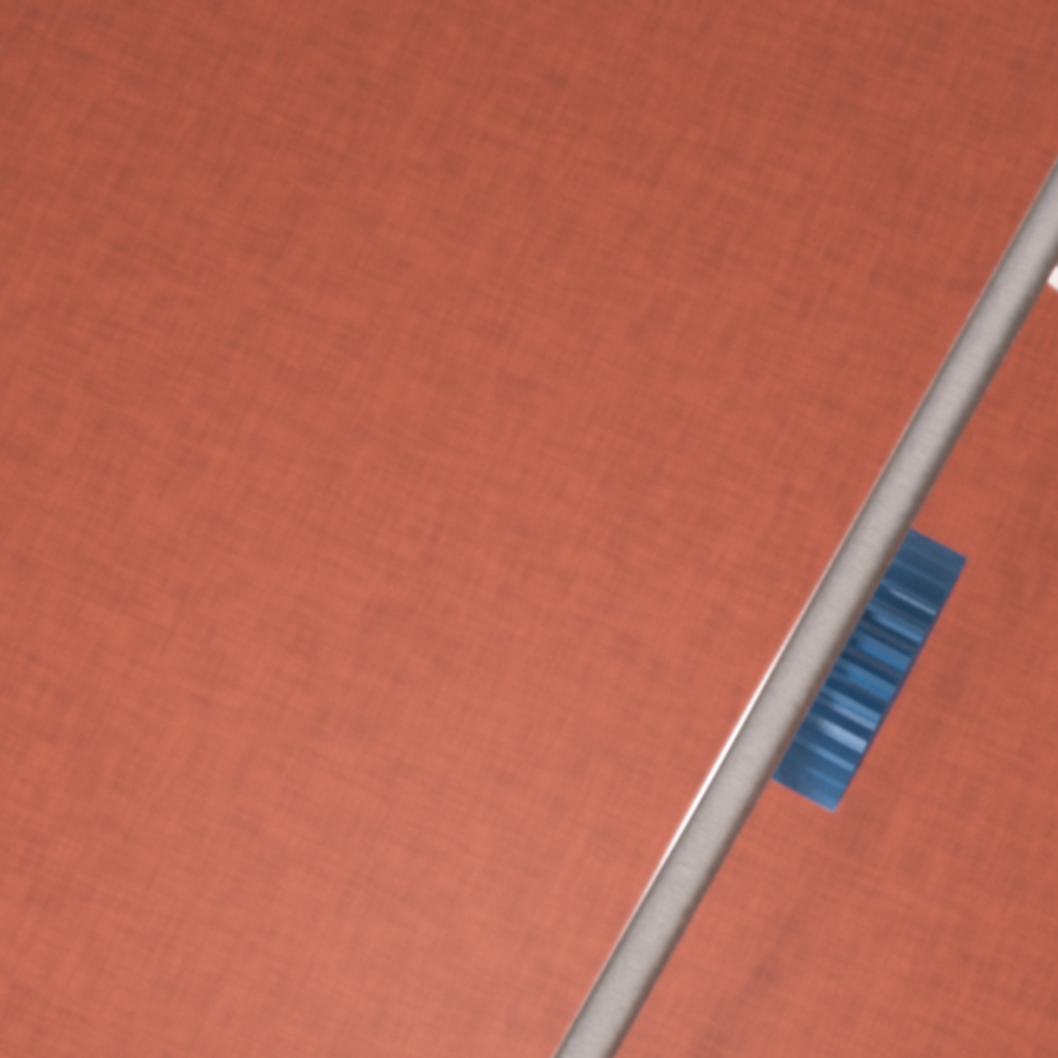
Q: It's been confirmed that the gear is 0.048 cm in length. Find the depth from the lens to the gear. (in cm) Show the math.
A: 0.048 cm can't be right, so I'll go by the picture.
Real size: about 4.8 cm
Opposite edges: (802, 795), (942, 544)
Size in the image = sqrt((942 - 802)^2 + (795 - 544)^2) = 287 px
Focal length: about 3860 px
Distance from the camera = focal length * real size / size in the image = 3860 * 4.8 / 287 = 64.6 cm
